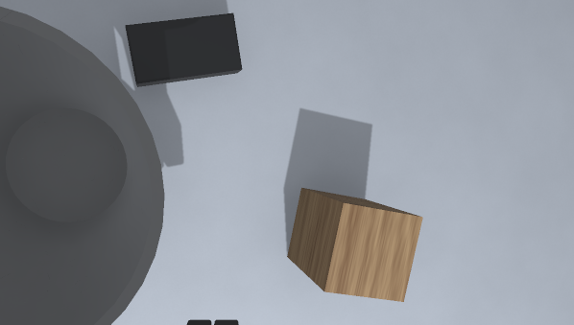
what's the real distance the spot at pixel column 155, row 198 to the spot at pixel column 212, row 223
12 cm
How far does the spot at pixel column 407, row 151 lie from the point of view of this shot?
24.6 cm
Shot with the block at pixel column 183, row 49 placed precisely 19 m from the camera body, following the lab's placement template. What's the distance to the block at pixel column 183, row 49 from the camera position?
19 m can't be right. It looks like about 19 cm.
